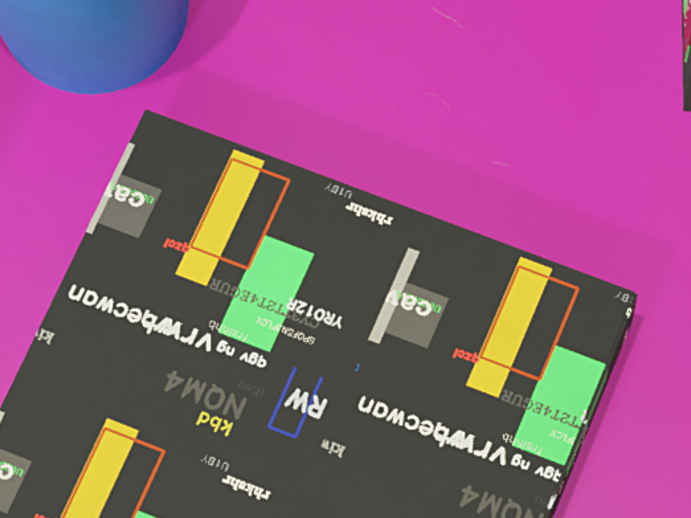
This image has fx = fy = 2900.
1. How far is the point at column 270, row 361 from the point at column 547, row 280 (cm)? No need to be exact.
8 centimetres
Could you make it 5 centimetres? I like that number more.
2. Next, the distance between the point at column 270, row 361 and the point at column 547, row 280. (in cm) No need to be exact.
8 centimetres
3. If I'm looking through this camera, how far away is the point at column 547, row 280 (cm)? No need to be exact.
83 centimetres
